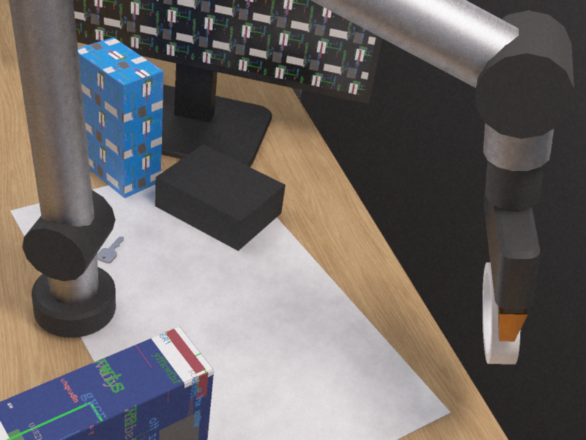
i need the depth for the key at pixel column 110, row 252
About 38.5 inches.
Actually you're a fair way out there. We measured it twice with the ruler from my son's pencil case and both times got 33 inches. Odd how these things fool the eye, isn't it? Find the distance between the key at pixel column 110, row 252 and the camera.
33 inches.
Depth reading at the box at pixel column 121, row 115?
About 33.3 inches.
